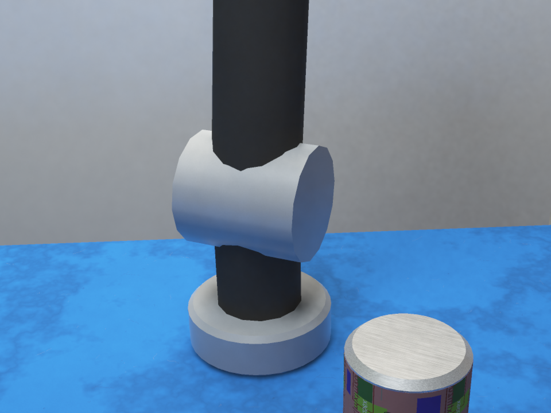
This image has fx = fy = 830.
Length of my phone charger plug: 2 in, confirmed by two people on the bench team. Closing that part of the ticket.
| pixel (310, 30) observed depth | 40 in |
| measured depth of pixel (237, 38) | 21 in |
